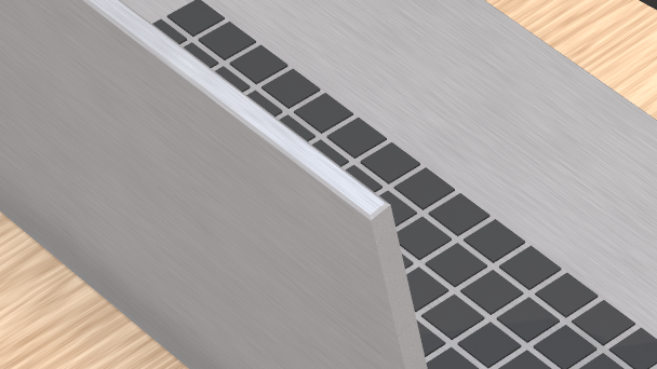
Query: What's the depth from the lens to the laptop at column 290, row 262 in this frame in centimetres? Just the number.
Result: 110.7
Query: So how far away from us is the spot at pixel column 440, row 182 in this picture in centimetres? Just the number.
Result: 131.3
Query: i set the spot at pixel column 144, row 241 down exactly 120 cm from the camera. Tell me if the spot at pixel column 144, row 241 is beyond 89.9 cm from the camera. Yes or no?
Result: Yes
